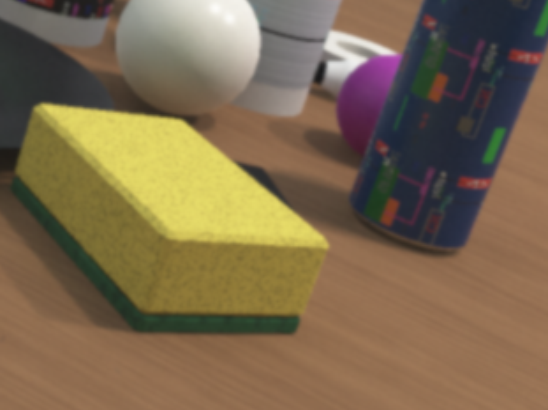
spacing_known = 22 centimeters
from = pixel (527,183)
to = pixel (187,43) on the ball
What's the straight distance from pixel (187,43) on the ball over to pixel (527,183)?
I'll go with the given 22 centimeters.
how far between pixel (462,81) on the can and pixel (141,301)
It comes to 18.7 centimeters.
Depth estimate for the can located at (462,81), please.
It's 53.1 centimeters away.
